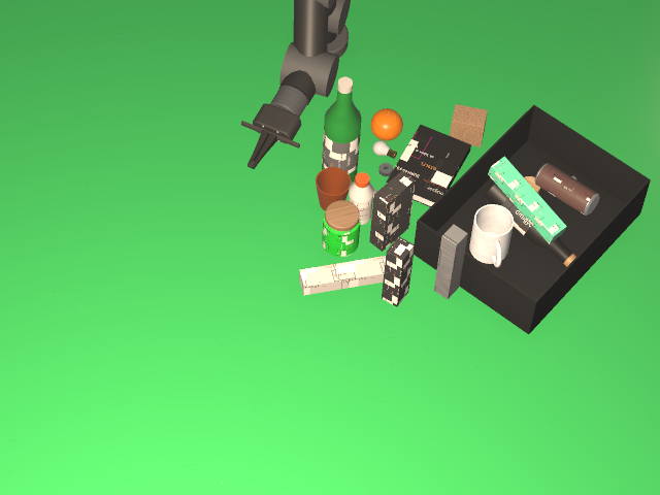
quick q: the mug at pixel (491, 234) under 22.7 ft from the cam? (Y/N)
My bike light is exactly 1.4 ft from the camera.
Y
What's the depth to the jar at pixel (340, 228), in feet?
12.7 ft
